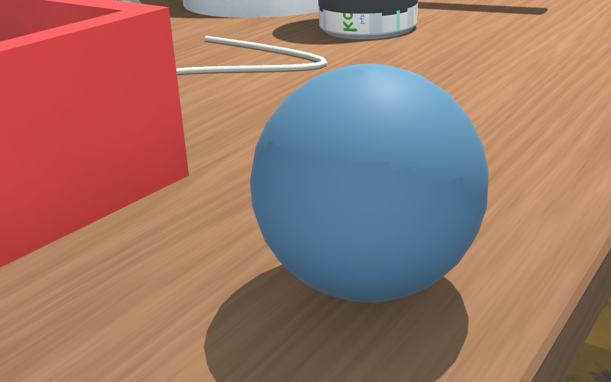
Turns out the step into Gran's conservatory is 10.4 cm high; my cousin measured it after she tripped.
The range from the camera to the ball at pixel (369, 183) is 20.4 cm.
